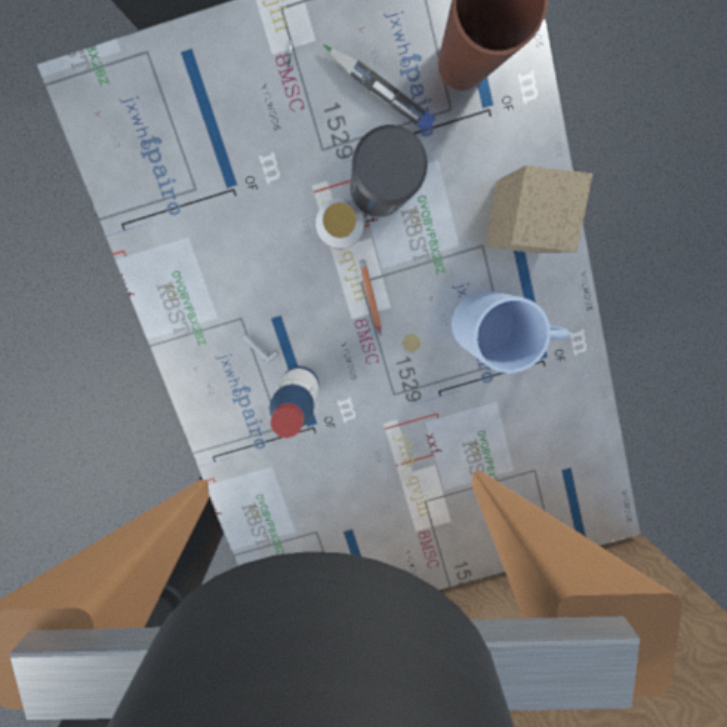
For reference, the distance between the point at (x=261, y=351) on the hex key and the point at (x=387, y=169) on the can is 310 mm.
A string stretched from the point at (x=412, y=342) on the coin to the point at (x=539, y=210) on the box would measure 239 mm.
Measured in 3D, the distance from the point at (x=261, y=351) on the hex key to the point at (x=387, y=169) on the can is 310 mm.
